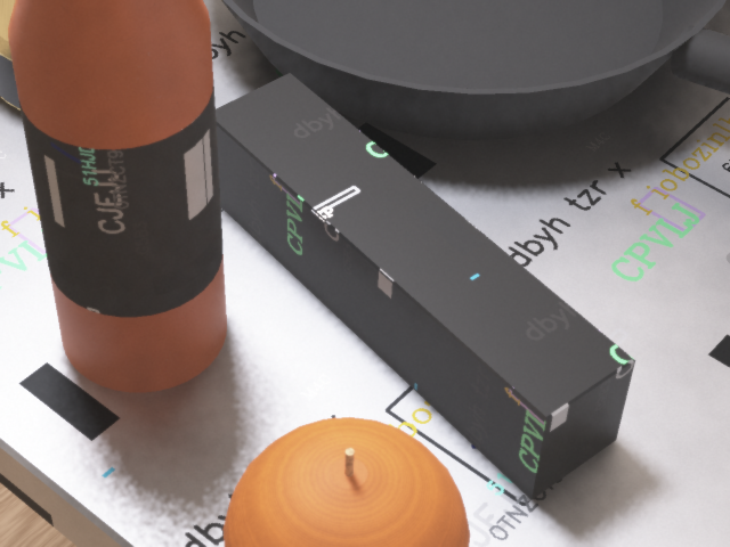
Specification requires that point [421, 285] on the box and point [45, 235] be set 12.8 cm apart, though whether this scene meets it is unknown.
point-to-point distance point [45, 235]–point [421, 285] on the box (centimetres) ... 12.6
